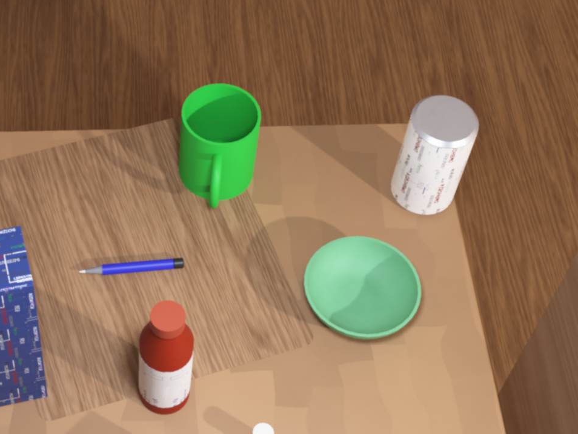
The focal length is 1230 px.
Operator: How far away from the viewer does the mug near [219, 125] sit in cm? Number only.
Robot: 129.2
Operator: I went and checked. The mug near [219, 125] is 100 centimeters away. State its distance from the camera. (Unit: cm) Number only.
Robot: 100
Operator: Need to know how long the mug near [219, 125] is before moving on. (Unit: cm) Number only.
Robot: 9.9
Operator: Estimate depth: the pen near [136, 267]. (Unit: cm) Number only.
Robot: 93.9
